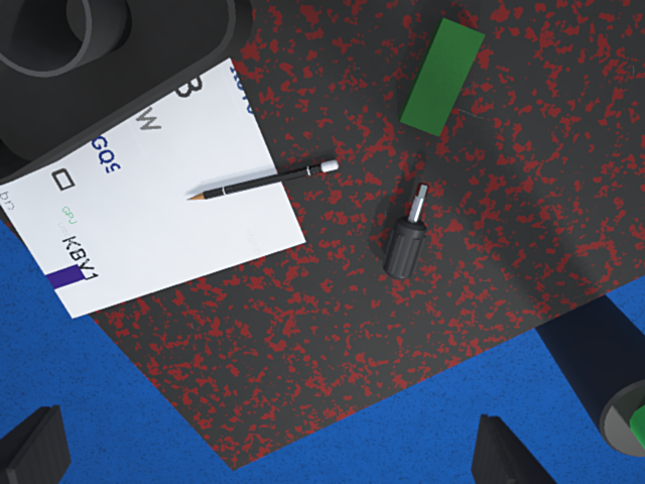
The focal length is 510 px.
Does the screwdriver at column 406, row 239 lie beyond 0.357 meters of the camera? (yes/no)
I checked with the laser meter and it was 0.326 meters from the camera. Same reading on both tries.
No
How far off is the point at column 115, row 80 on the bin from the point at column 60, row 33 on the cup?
0.037 meters
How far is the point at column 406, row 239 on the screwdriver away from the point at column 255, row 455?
It comes to 0.239 meters.
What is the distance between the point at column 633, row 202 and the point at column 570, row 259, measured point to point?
Straight line: 0.053 meters.
